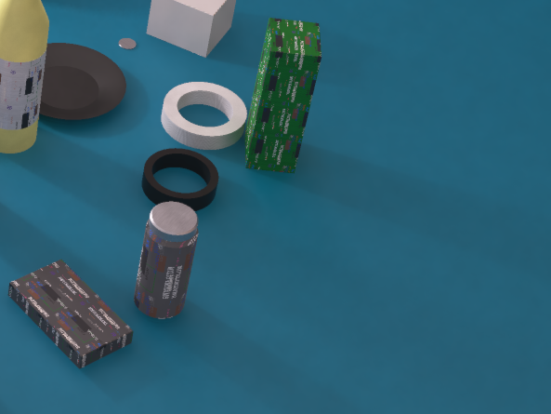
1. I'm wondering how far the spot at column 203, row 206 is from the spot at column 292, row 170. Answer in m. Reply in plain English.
A straight line from the spot at column 292, row 170 to the spot at column 203, row 206 would be 0.15 meters long.
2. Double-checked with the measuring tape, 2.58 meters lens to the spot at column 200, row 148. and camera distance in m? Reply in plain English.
The spot at column 200, row 148 sits 2.58 meters from the camera.
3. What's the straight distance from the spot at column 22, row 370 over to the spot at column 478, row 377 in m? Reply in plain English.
A string stretched from the spot at column 22, row 370 to the spot at column 478, row 377 would measure 0.55 meters.
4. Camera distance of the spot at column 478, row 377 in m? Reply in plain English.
The distance from the camera to the spot at column 478, row 377 is 2.36 meters.
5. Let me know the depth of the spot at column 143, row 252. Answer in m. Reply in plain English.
The z-distance from the camera to the spot at column 143, row 252 is 2.29 meters.
